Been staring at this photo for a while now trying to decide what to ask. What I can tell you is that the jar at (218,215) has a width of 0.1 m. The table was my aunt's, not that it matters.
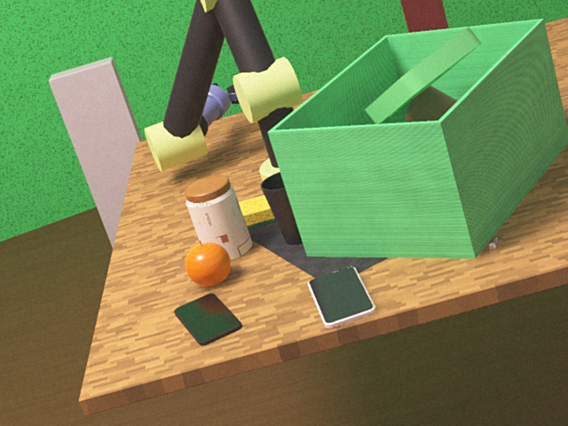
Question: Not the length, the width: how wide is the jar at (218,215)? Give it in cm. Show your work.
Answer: Actual span = 10.0 cm (your figure)
No estimate is needed, so the answer is 10.0 cm.
